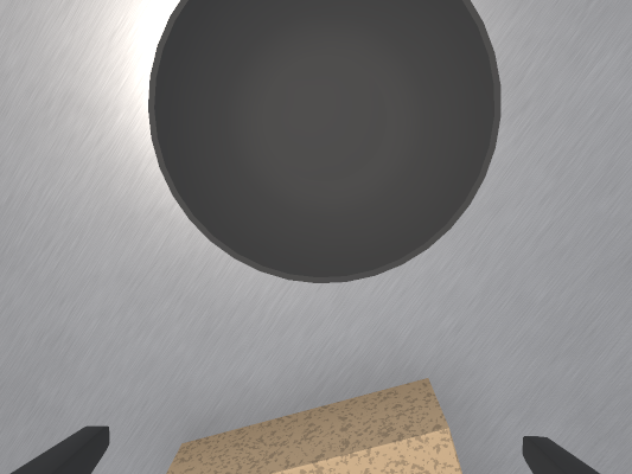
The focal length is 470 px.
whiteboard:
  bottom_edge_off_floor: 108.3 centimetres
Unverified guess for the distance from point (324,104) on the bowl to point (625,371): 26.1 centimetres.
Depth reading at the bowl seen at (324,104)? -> 26.1 centimetres.
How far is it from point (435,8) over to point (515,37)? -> 6.1 centimetres.
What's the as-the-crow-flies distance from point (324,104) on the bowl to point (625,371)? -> 23.7 centimetres.
